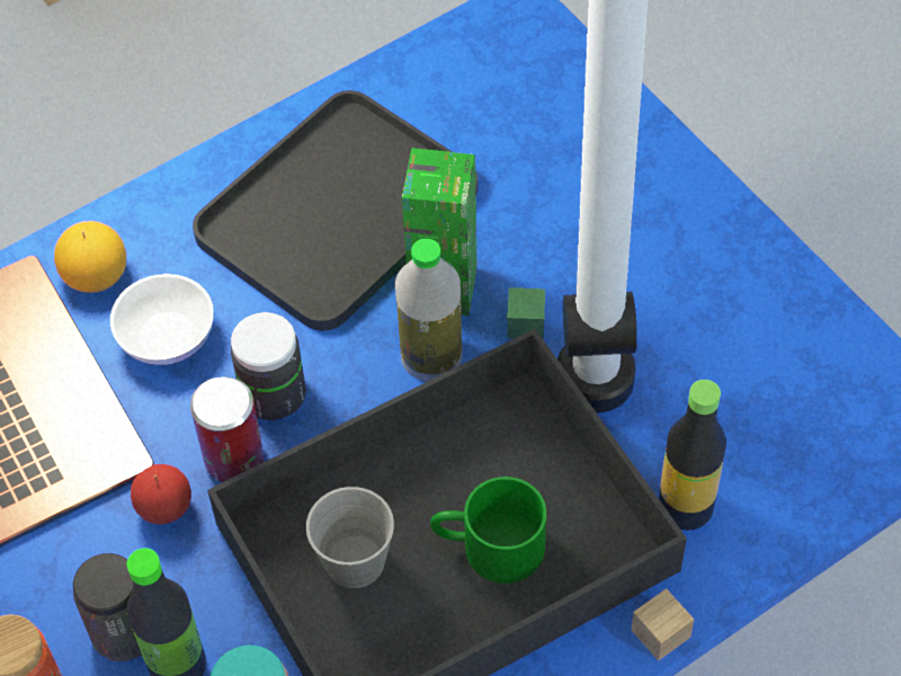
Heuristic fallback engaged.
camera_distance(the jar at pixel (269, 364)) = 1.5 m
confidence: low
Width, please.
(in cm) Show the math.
Distance from the camera ≈ 206.9 cm
Opposite edges: (234, 371), (301, 361)
Size in pixels = √((301 − 234)² + (371 − 361)²) = 68 px
Focal length ≈ 1920 px
Actual size = distance from the camera × size in pixels ÷ focal length = 206.9 × 68 ÷ 1920 = 7.3 cm
